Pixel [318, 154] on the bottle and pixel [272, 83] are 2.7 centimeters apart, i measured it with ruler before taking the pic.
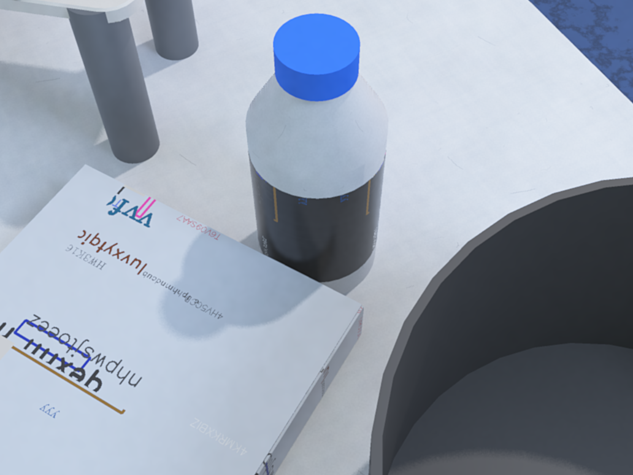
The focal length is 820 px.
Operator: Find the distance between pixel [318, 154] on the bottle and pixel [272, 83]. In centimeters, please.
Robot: 2.7
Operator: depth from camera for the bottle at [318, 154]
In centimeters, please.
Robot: 25.4
